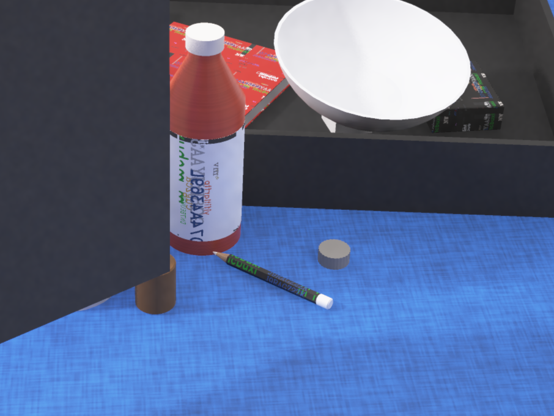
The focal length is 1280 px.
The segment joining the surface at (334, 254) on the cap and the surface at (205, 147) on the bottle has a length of 14.5 centimeters.
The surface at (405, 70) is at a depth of 123.9 centimeters.
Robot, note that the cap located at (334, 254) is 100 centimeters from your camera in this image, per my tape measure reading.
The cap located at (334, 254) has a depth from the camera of 100 centimeters.
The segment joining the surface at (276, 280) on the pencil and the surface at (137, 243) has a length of 16.9 centimeters.
